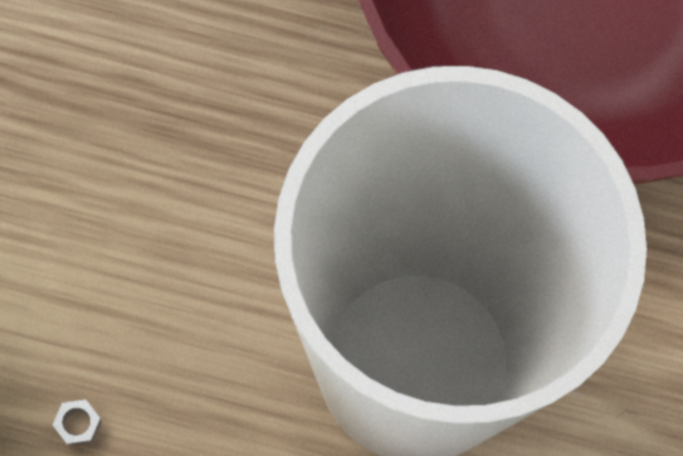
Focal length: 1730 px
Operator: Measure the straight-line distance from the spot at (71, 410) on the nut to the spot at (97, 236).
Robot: Roughly 44 millimetres.
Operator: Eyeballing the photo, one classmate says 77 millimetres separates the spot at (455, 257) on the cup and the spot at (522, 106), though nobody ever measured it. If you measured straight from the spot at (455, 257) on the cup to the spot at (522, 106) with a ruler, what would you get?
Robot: That's roughly 79 millimetres.
